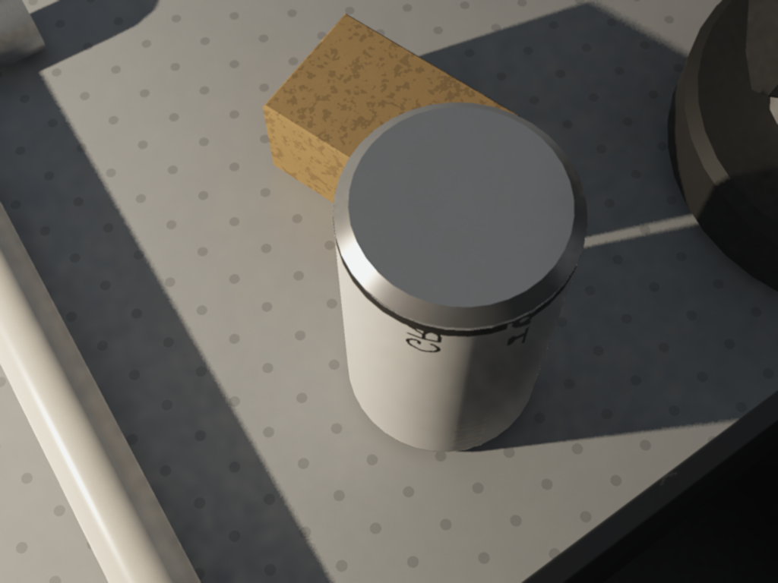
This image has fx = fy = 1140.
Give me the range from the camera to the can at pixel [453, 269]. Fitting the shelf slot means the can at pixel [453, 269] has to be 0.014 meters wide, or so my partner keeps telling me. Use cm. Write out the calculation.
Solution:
Actual span ≈ 6.5 cm
Edge pixels: (335, 234), (559, 314)
Apparent span = sqrt((559 - 335)^2 + (314 - 234)^2) = 238 px
Depth = focal length * actual span / apparent span = 1140 * 6.5 / 238 = 31.1 cm
